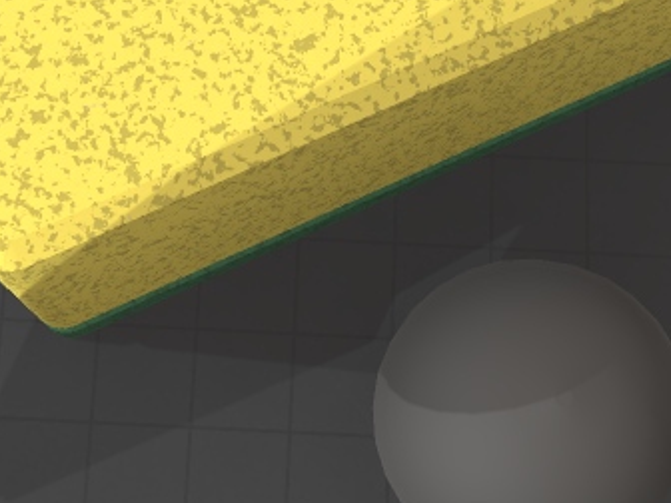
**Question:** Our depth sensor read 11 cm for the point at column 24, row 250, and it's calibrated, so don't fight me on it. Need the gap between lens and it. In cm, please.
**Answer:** 11

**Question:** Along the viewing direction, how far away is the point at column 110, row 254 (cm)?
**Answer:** 12

